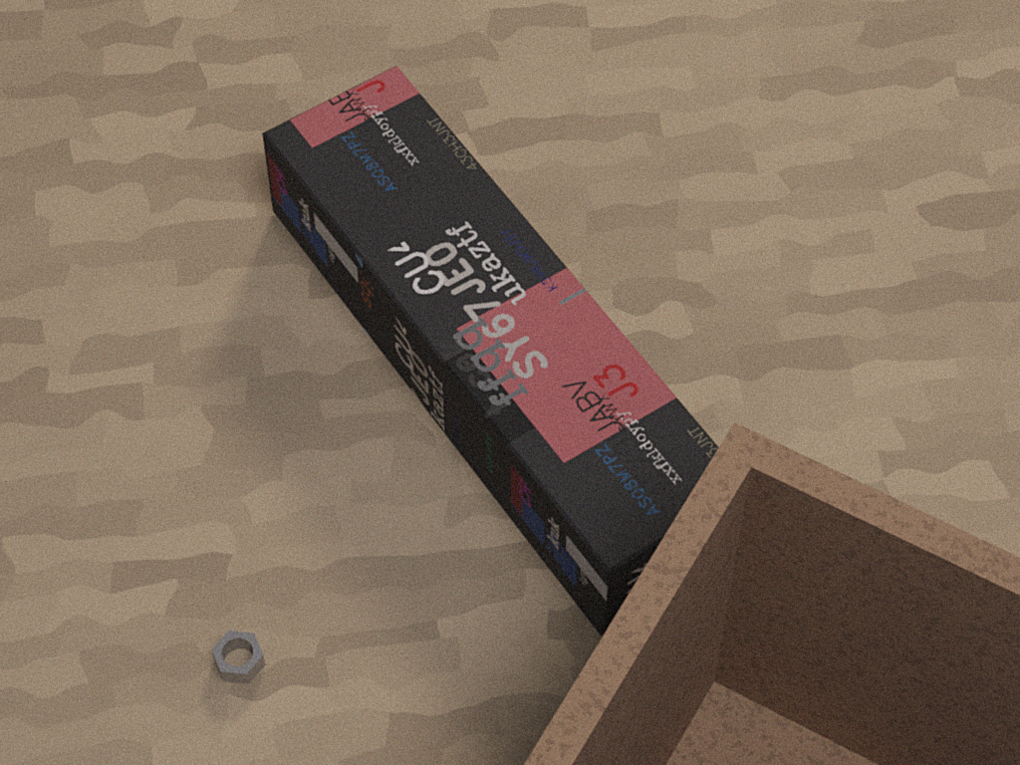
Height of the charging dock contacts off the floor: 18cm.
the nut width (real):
1.3cm.
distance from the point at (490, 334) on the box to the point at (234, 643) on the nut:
11.4cm.
